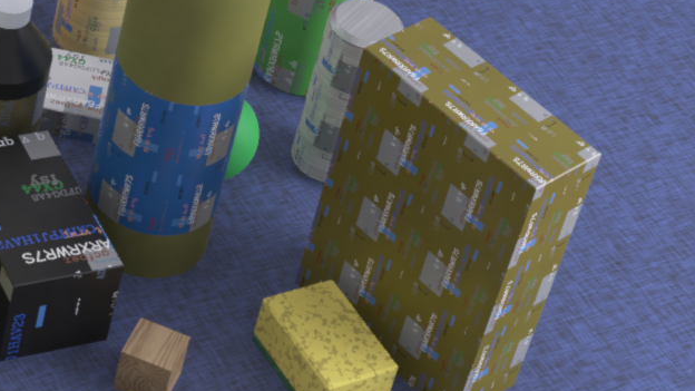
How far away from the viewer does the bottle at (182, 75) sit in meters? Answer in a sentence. The bottle at (182, 75) has a depth from the camera of 1.67 metres.
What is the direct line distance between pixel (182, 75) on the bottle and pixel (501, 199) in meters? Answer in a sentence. The Euclidean distance from pixel (182, 75) on the bottle to pixel (501, 199) measures 0.22 metres.
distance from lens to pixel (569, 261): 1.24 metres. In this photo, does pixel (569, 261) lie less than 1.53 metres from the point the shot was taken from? yes
